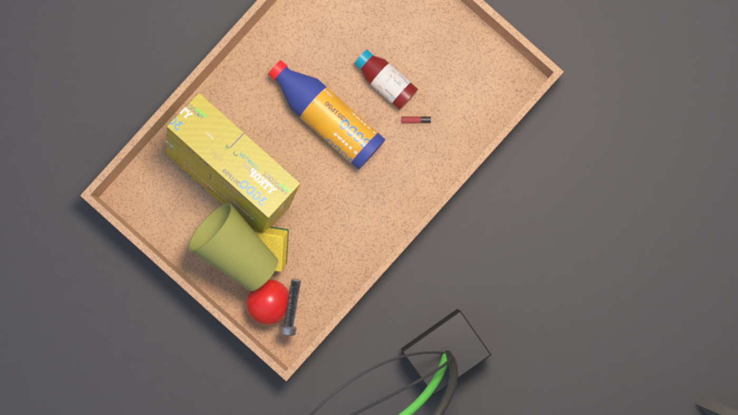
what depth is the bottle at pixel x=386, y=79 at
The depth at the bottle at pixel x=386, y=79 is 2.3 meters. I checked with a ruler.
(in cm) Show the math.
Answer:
Distance = 230.0 cm, as given
So the depth is 230.0 cm.
